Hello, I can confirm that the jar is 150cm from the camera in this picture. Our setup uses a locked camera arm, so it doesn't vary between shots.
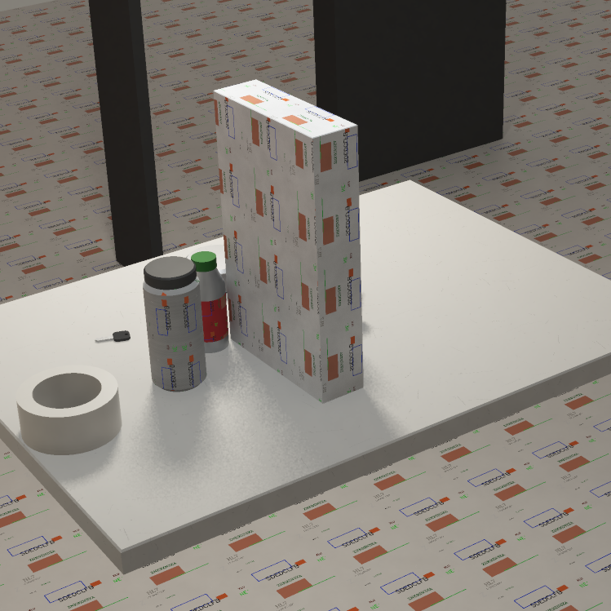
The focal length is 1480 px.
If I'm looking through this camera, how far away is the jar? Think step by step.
Depth ≈ 150.0 cm (your figure)
Answer: 150.0 cm
